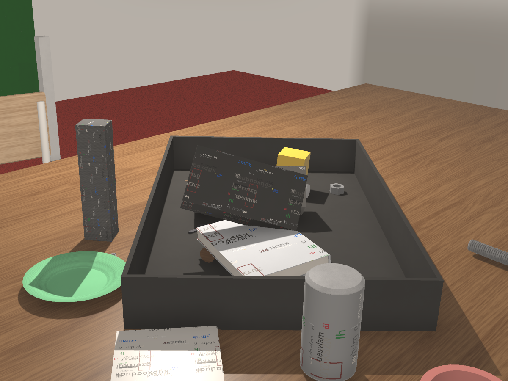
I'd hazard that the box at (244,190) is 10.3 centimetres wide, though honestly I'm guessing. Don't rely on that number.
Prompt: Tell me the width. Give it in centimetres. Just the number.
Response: 9.8

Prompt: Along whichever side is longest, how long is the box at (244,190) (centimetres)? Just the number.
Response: 17.5

